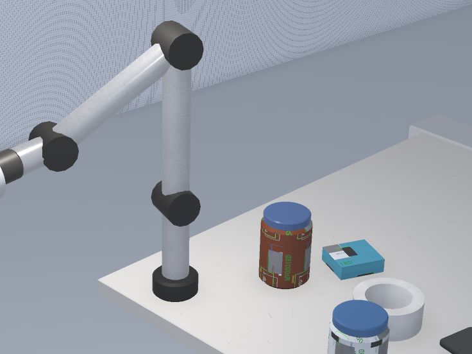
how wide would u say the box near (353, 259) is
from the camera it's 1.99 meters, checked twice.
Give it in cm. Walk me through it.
Depth ≈ 199.0 cm (given)
Endpoints: (326, 264), (379, 254)
Size in the image = √((379 − 326)² + (264 − 254)²) = 54 px
Focal length ≈ 1160 px
Actual size = depth × size in the image / focal length = 199.0 × 54 / 1160 = 9.3 cm
